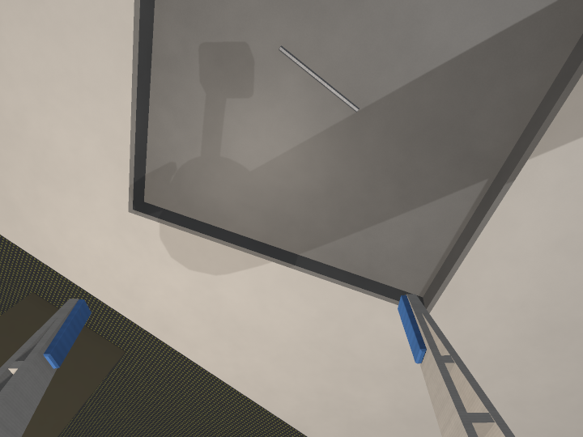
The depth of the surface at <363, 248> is 32.1 centimeters.
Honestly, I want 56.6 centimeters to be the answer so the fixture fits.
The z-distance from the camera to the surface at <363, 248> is 32.1 centimeters.
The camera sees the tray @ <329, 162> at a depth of 29 centimeters.
